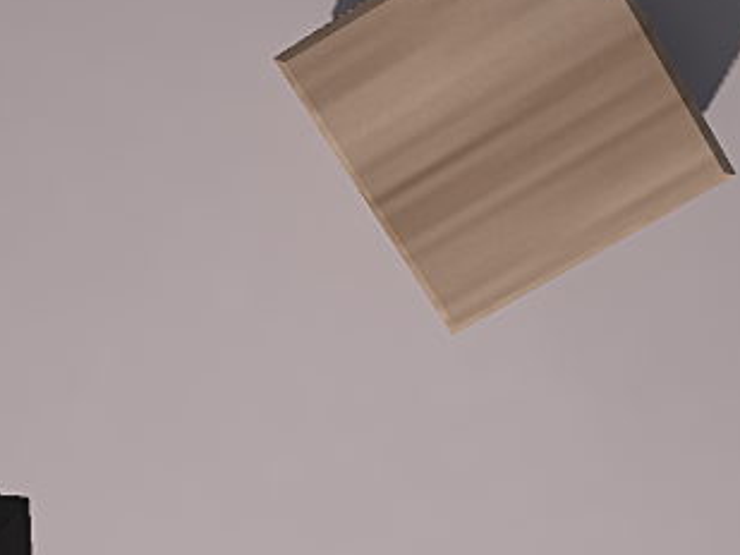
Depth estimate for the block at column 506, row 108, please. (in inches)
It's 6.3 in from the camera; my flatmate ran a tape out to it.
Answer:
6.3 in
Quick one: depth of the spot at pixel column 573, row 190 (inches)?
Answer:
about 6.4 in
